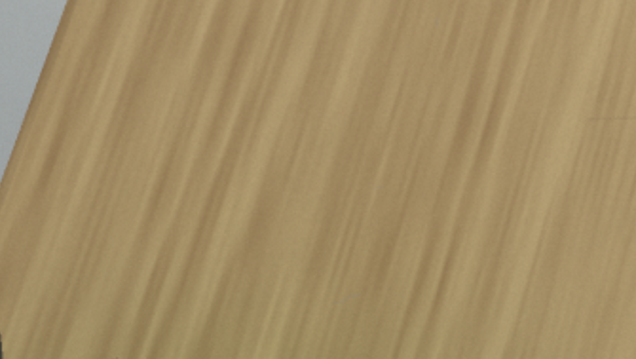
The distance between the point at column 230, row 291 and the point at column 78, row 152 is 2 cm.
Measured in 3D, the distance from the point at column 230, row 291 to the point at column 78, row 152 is 2 cm.
